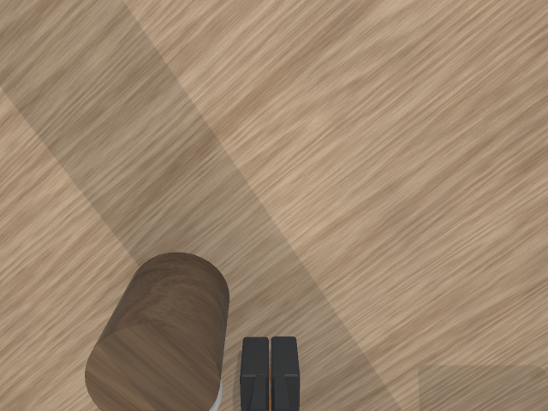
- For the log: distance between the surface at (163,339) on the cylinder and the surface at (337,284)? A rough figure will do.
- 8 centimetres.
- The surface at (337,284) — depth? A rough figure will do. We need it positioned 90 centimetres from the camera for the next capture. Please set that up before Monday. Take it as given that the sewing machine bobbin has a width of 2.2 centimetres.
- 18 centimetres.
